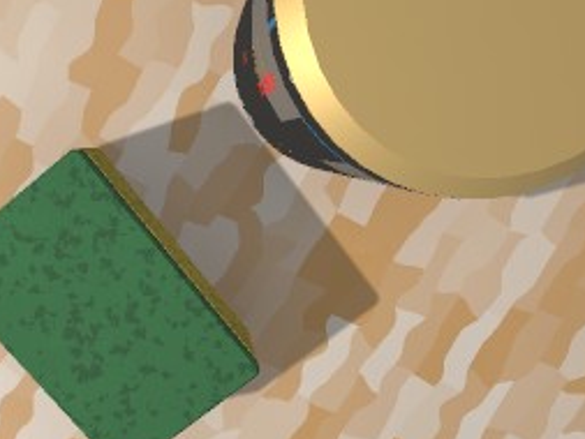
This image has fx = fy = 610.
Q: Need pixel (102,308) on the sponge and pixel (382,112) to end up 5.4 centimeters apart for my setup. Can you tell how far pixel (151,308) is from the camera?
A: ~17.7 centimeters
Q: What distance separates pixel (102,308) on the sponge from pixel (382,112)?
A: ~10.7 centimeters
